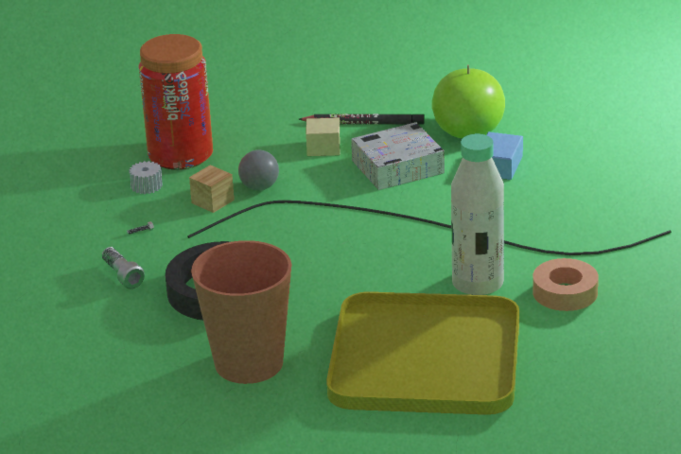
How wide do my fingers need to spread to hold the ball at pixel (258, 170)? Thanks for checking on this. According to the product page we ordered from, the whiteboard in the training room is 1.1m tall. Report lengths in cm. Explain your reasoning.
Depth ≈ 211.7 cm
Endpoints: (244, 184), (272, 156)
Size in pixels = sqrt((272 - 244)^2 + (184 - 156)^2) = 40 px
Focal length ≈ 2030 px
Actual size = depth * size in pixels / focal length = 211.7 * 40 / 2030 = 4.2 cm
